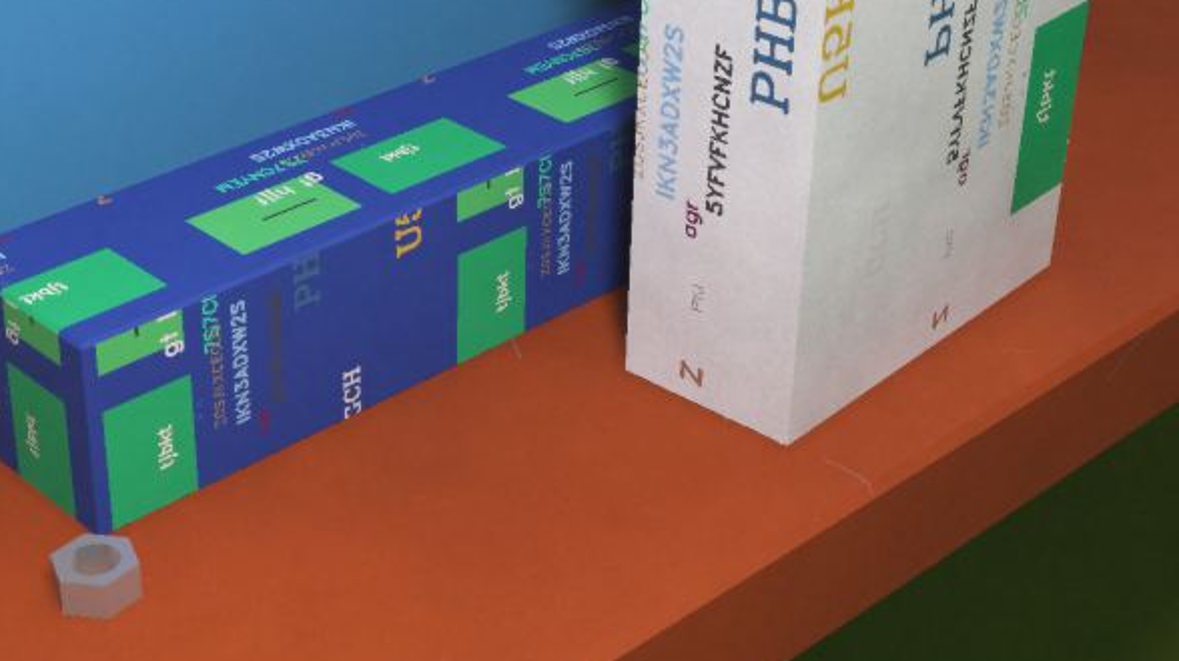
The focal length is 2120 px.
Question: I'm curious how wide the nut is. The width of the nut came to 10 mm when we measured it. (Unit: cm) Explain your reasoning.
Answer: True size = 1.0 cm (your figure)
So the width is 1.0 cm.
